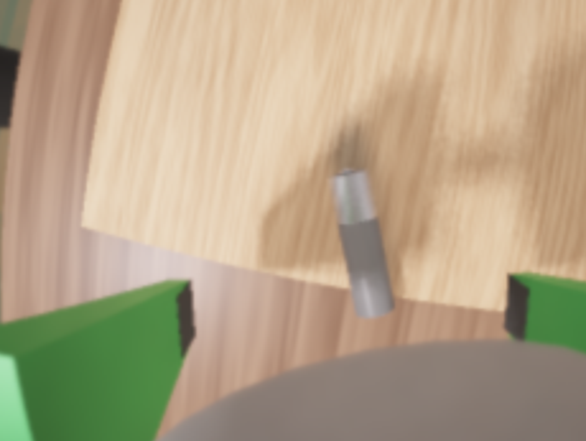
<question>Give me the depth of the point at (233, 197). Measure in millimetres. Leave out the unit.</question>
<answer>183</answer>
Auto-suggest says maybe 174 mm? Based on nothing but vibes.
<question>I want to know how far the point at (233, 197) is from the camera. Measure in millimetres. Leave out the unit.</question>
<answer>183</answer>
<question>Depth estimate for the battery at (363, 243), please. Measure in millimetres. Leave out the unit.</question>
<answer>167</answer>
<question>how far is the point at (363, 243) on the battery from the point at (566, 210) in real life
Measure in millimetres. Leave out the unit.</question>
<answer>80</answer>
